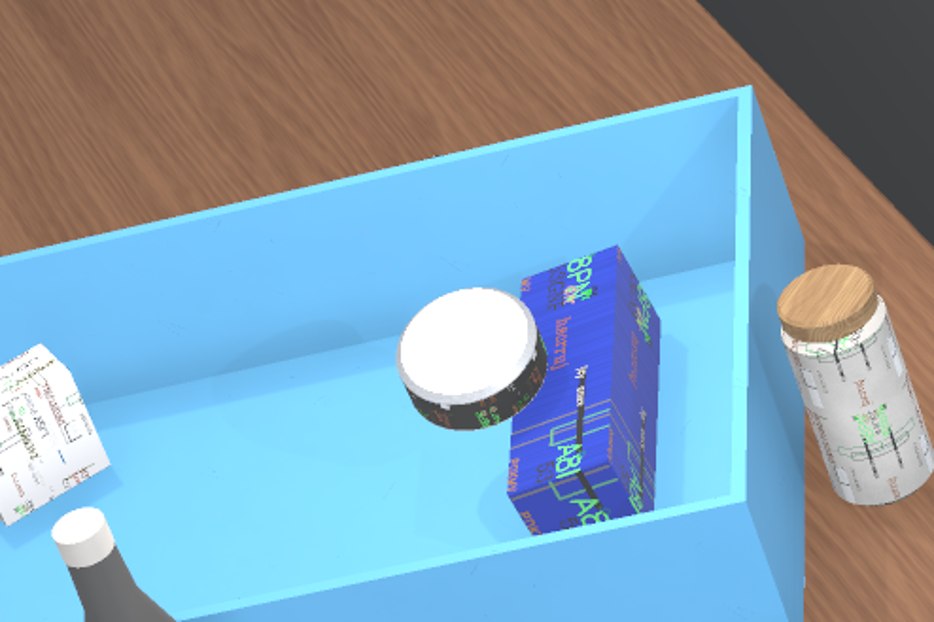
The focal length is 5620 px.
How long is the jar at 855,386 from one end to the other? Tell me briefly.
Roughly 0.5ft.
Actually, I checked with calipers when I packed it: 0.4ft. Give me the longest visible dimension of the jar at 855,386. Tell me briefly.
0.4ft end to end.
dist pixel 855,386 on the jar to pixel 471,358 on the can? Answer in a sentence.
It comes to 0.7ft.
